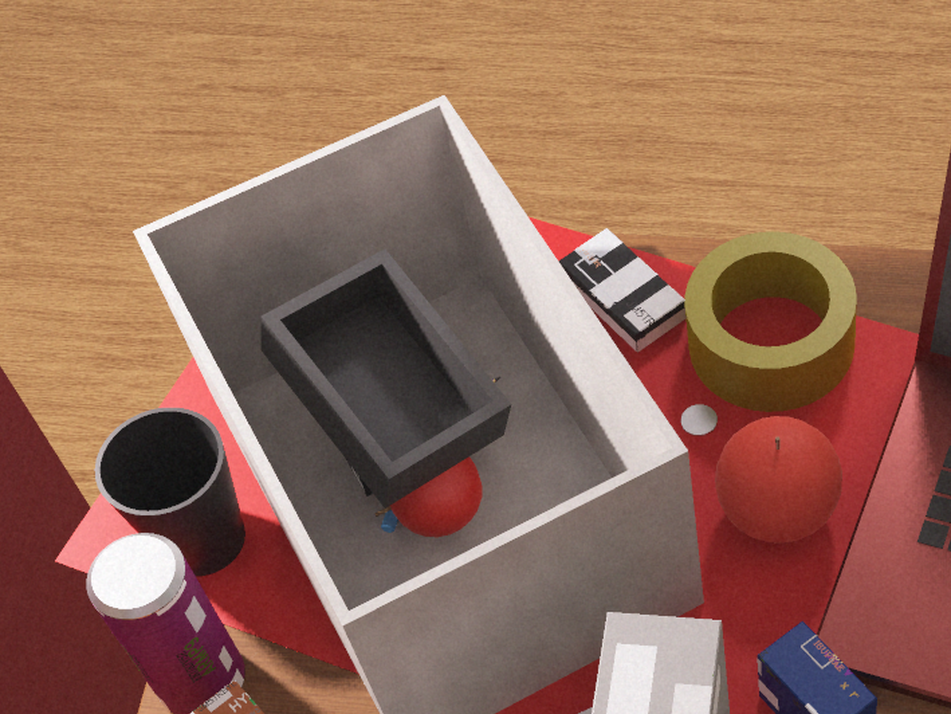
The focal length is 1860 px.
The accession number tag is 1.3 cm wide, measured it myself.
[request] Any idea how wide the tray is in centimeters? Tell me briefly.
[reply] Approximately 13 cm.
